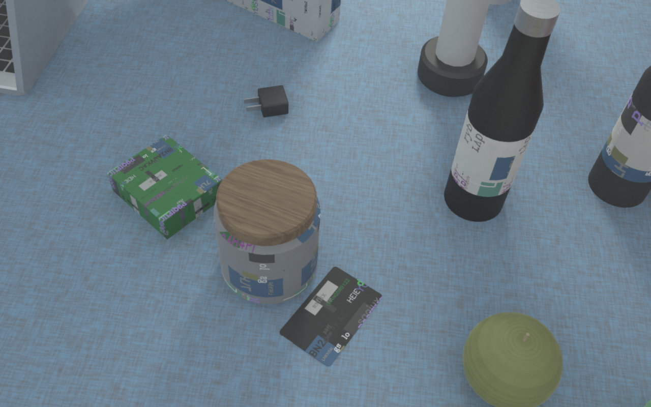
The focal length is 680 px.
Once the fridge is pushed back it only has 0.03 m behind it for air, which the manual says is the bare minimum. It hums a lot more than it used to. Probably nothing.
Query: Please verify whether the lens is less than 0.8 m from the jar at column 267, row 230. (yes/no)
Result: Yes
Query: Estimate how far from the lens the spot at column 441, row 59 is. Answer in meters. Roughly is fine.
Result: 0.76 m
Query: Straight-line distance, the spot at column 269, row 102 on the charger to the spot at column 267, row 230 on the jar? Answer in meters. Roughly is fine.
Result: 0.25 m
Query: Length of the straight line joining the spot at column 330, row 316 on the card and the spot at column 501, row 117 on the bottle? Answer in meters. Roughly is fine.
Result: 0.22 m
